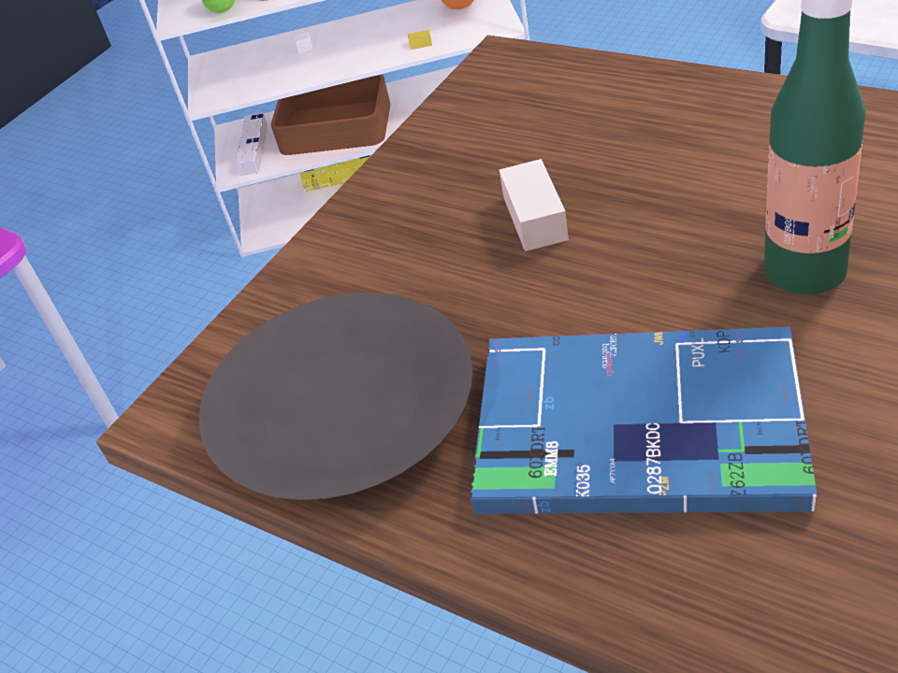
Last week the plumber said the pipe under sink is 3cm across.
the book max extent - 21cm.
